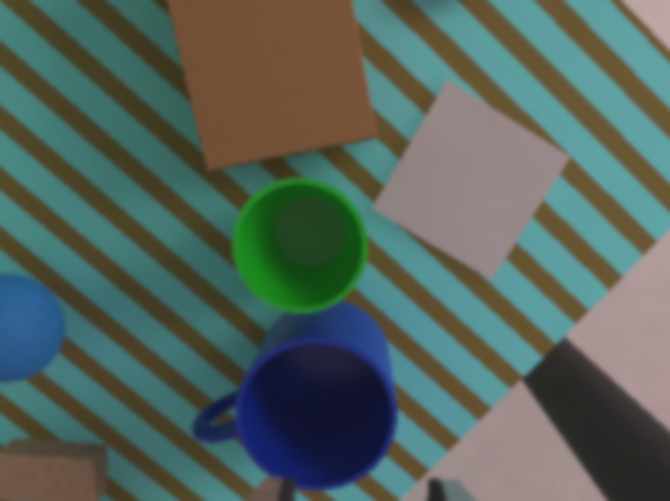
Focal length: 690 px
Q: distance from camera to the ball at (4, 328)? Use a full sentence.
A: Relative to the camera, the ball at (4, 328) sits at a depth of 39.8 centimeters.
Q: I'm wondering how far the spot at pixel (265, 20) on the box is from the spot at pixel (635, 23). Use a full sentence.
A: Between the spot at pixel (265, 20) on the box and the spot at pixel (635, 23), the distance is 22.3 centimeters.
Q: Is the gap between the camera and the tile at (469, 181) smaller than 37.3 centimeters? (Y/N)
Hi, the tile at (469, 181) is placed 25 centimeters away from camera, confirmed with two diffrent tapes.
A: Y.
